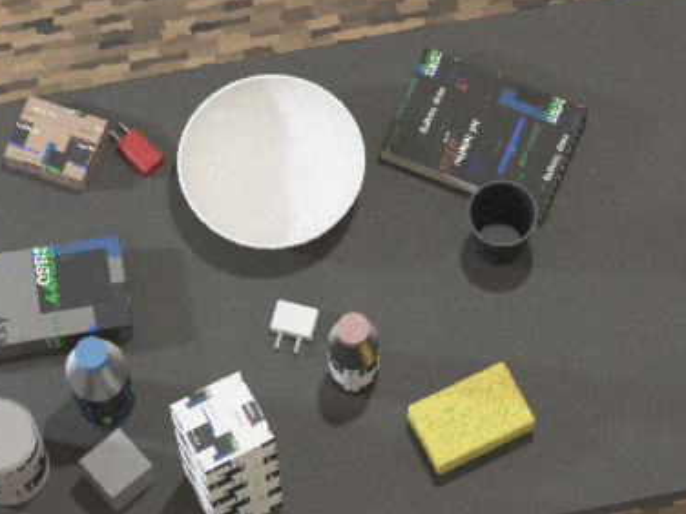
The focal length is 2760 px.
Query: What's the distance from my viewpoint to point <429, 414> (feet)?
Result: 8.6 feet.
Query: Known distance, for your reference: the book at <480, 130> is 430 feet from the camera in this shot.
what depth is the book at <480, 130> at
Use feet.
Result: Roughly 8.9 feet. The 430 feet figure must have the wrong number or unit.
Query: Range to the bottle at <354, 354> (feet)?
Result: 8.4 feet.
